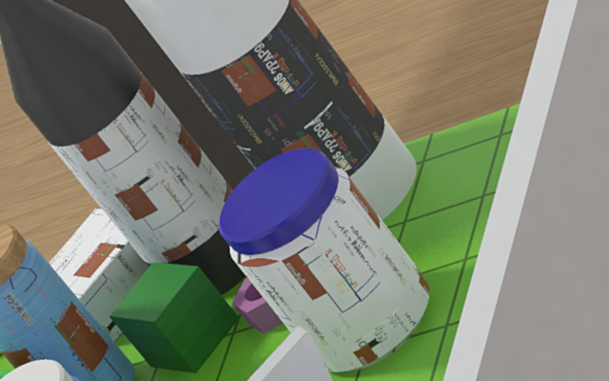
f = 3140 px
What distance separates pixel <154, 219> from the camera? approx. 2.06 m
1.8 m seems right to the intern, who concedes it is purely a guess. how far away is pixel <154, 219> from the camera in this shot approx. 2.06 m
